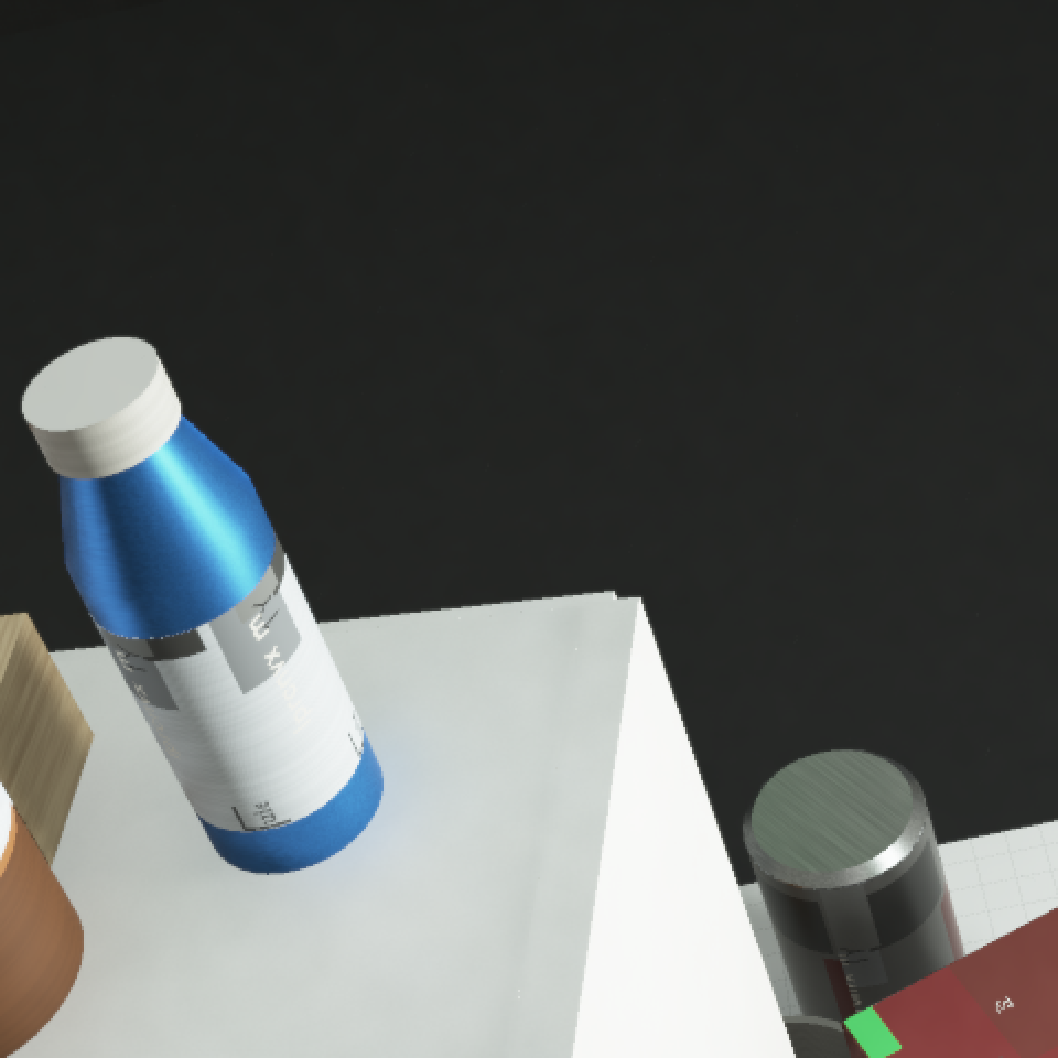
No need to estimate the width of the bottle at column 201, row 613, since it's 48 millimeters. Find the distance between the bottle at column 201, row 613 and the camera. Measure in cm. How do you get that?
Real size: about 4.8 cm, as given
Opposite edges: (109, 649), (286, 560)
Size in pixels = sqrt((286 - 109)^2 + (649 - 560)^2) = 198 px
Focal length: about 2470 px
Distance from the camera = focal length * real size / size in pixels = 2470 * 4.8 / 198 = 59.9 cm
